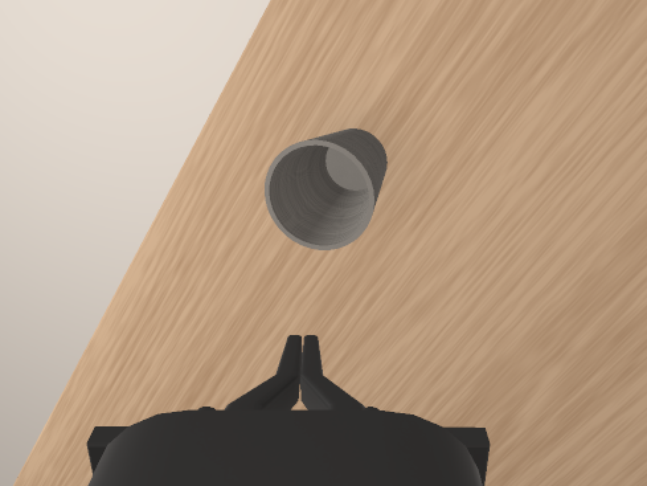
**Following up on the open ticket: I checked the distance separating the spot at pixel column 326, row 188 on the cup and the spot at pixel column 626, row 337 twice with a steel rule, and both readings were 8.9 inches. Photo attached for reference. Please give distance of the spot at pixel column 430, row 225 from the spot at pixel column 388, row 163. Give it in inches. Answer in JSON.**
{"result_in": 2.1}

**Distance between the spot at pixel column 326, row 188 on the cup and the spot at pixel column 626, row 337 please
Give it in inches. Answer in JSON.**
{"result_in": 8.9}

